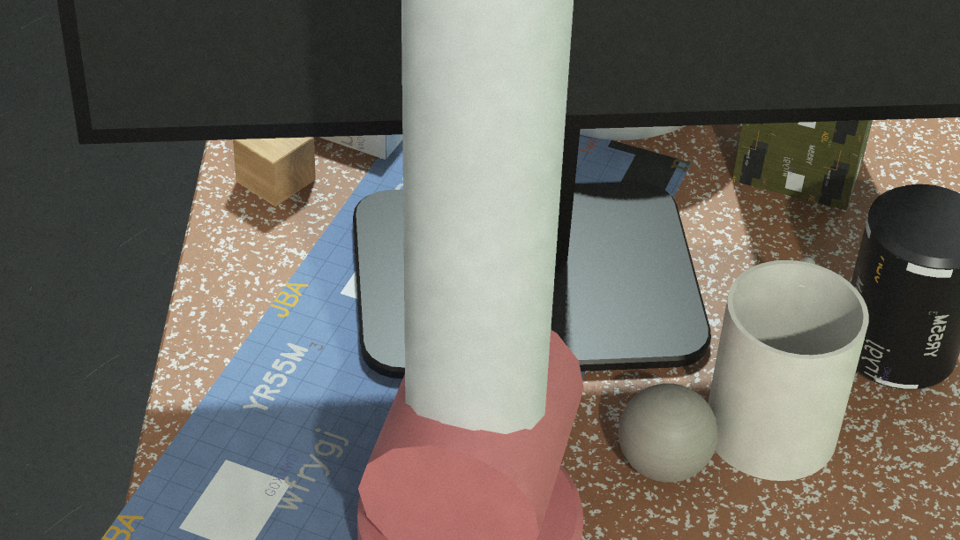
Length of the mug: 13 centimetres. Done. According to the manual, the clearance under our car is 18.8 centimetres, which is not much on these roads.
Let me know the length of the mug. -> It's 13 centimetres long.
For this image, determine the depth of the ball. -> It's 96.6 centimetres away.
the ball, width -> 5.5 centimetres wide.
